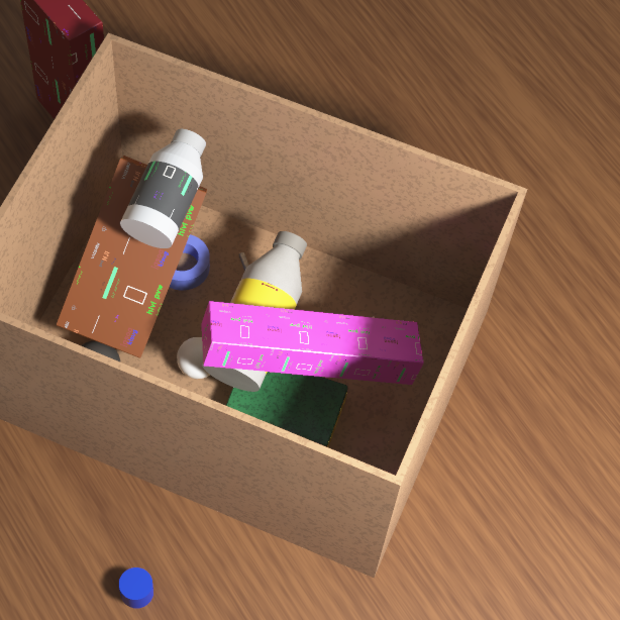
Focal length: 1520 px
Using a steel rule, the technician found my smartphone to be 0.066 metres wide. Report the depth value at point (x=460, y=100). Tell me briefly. Looks like 1.63 metres.
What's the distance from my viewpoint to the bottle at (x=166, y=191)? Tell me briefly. Looks like 1.34 metres.
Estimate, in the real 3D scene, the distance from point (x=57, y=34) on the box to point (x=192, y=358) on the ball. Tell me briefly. Roughly 0.33 metres in a straight line.
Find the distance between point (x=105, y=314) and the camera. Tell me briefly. Roughly 1.41 metres.
